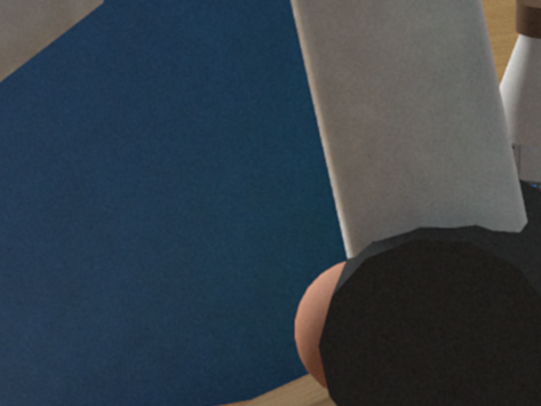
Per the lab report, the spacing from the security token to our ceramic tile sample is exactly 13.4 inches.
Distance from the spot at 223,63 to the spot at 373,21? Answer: 77.3 inches
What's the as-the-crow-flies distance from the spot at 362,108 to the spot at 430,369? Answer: 3.3 inches
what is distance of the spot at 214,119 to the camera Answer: 123.6 inches
